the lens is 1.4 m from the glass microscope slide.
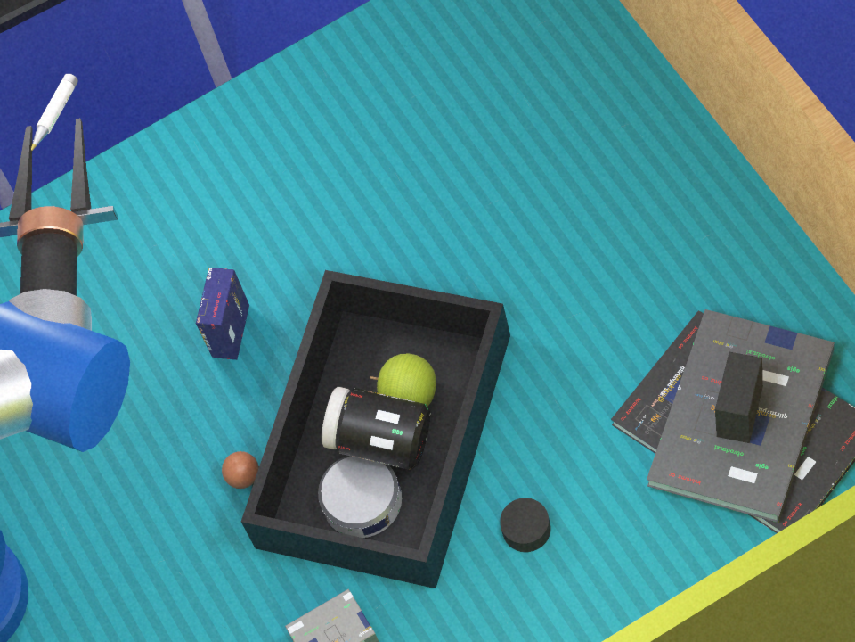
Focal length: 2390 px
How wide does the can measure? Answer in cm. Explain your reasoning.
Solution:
Distance ≈ 250.2 cm
Endpoints: (319, 488), (400, 507)
Span in pixels = √((400 − 319)² + (507 − 488)²) = 83 px
True span = distance × span in pixels / focal length = 250.2 × 83 / 2390 = 8.7 cm
